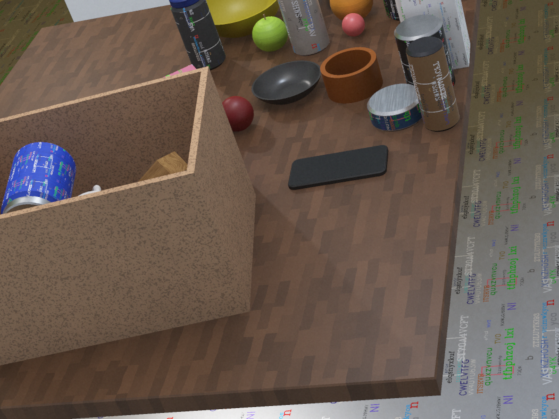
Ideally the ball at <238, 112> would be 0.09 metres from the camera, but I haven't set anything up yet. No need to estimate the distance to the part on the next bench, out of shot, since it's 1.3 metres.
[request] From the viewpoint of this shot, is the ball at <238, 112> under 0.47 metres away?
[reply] no
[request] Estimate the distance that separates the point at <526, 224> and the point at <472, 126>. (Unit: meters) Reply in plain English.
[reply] Just about 0.49 metres.
